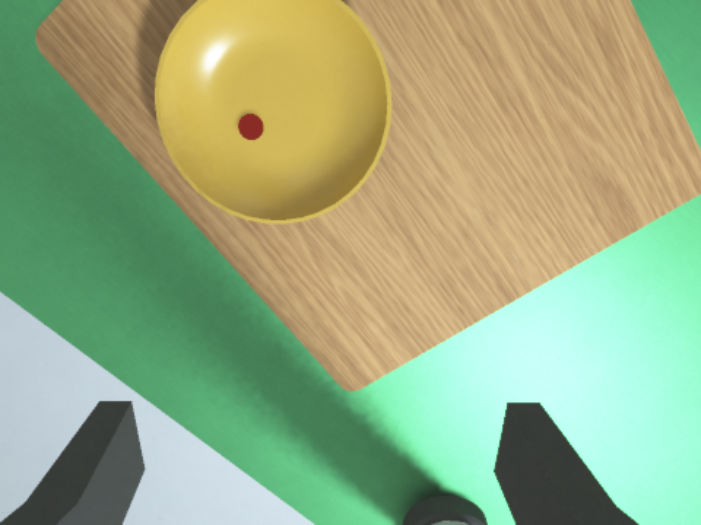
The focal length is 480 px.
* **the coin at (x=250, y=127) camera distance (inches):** 13.8
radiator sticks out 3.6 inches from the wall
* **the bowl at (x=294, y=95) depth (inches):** 13.6
